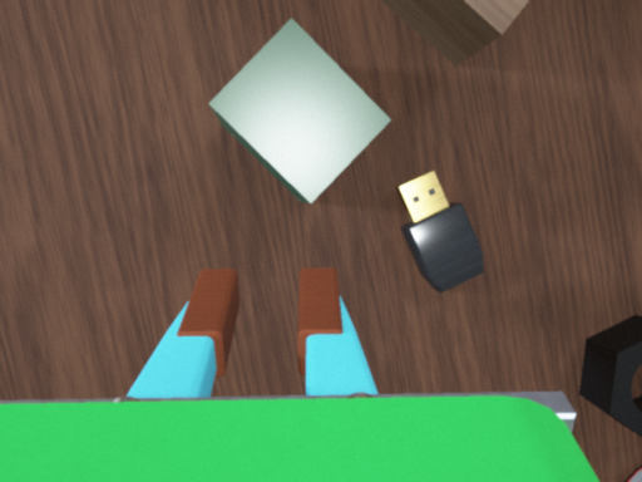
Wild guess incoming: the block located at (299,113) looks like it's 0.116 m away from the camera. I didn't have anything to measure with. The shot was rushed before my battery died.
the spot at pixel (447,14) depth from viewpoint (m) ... 0.149
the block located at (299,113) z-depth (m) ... 0.129
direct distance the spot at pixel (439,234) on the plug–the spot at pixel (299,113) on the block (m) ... 0.061
